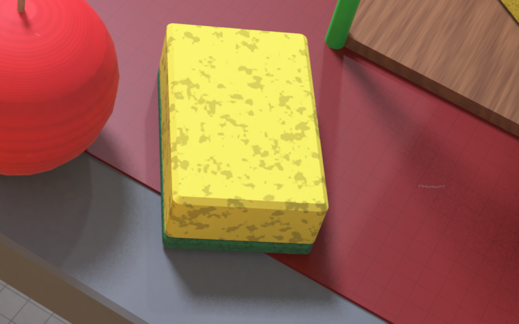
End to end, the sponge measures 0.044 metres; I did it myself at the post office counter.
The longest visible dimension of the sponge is 0.044 metres.
